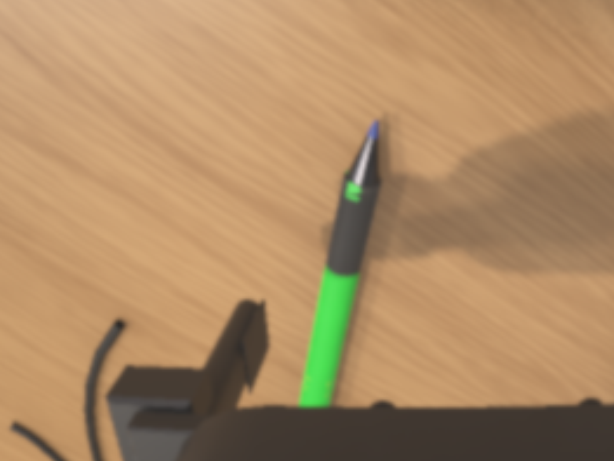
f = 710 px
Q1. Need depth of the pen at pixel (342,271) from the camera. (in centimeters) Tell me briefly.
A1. About 20.4 centimeters from the camera.

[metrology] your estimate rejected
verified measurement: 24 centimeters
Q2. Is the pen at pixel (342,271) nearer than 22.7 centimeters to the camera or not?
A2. nope

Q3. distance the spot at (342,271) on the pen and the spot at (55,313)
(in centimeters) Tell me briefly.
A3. 13.4 centimeters

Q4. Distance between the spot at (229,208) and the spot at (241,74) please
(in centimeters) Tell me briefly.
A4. Straight line: 5 centimeters.

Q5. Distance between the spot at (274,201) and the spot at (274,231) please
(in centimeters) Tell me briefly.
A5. Straight line: 1.3 centimeters.

